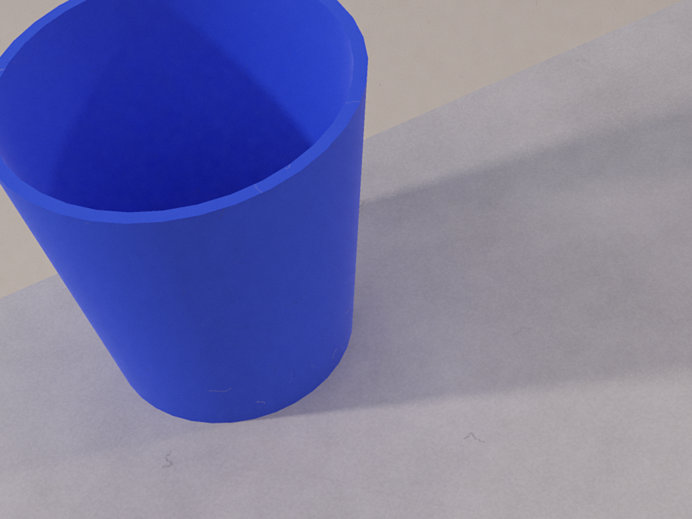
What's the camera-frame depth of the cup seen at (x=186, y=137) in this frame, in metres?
The camera is separated from the cup seen at (x=186, y=137) by 0.376 m.
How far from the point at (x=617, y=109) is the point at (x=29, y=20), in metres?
Going straight from the point at (x=29, y=20) to the point at (x=617, y=109) covers 1.226 m.
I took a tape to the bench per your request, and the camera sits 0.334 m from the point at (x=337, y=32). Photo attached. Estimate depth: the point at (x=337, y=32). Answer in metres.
The z-distance from the camera to the point at (x=337, y=32) is 0.334 m.
